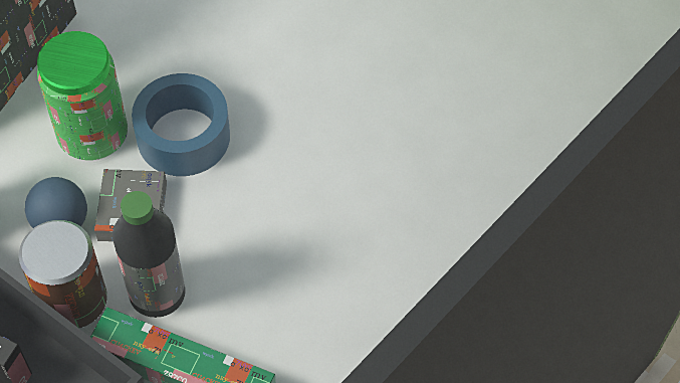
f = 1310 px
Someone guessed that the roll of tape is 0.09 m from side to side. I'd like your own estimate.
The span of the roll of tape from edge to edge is 0.1 m.
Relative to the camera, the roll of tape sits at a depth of 1.49 m.
